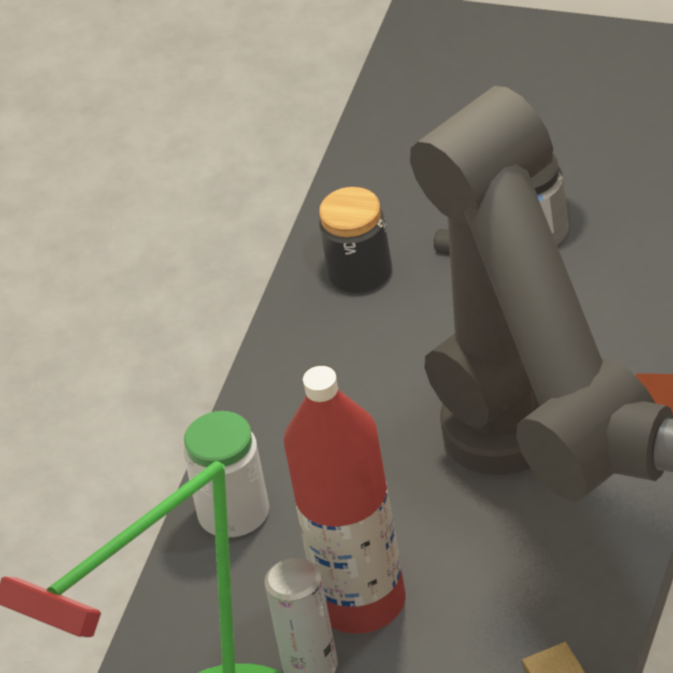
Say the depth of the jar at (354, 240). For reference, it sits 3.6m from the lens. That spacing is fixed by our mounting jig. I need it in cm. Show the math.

Depth = 360.0 cm (as stated)
Answer: 360.0 cm
